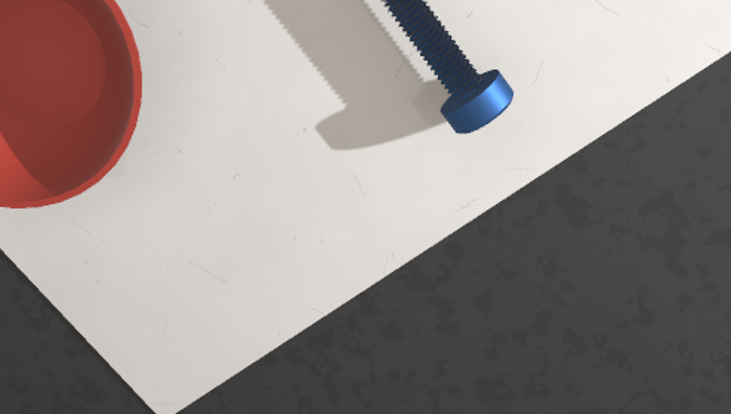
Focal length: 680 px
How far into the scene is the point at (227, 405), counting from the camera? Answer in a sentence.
The depth is 36.7 cm.
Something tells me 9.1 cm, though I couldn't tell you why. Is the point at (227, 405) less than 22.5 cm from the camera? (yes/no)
No.
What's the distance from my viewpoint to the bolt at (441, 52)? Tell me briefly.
Roughly 27.8 cm.
